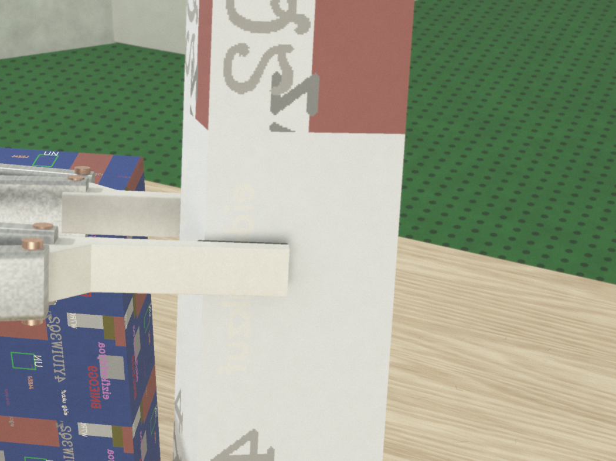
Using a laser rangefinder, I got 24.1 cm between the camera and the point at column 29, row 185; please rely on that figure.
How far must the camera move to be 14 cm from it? 10.1 cm
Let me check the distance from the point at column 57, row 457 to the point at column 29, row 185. about 13.4 cm
